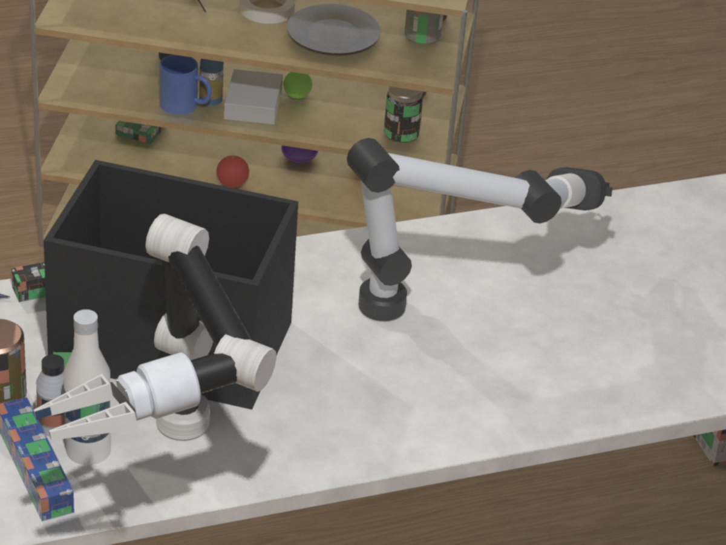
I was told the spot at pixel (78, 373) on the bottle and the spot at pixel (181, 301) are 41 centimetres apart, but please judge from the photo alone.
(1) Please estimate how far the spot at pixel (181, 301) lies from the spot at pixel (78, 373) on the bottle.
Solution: 16 centimetres.
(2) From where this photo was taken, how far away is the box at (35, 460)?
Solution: 265 centimetres.
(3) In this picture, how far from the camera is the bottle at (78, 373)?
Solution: 262 centimetres.
